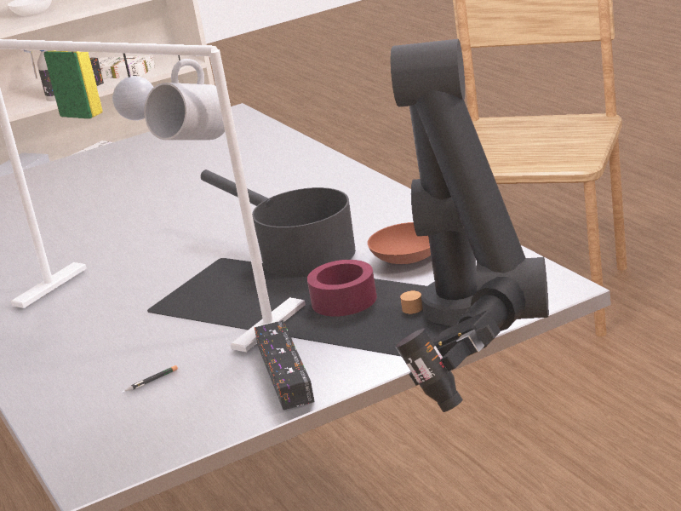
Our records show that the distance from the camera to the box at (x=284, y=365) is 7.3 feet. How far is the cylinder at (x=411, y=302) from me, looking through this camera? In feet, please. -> 7.9 feet.
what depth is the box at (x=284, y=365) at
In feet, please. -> 7.3 feet.
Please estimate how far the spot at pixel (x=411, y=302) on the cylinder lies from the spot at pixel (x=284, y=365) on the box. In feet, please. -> 1 foot.
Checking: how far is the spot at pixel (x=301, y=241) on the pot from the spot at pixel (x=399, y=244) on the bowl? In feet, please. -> 0.7 feet.
